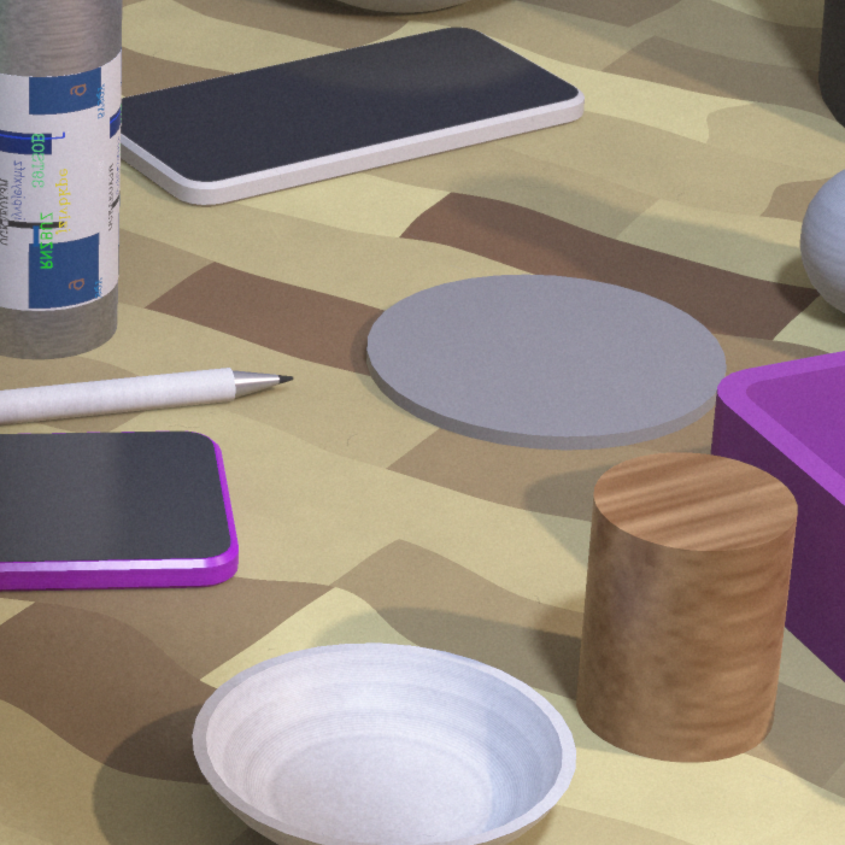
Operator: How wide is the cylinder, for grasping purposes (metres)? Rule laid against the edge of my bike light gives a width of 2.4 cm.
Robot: 0.045 m
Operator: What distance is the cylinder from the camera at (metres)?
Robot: 0.816 m
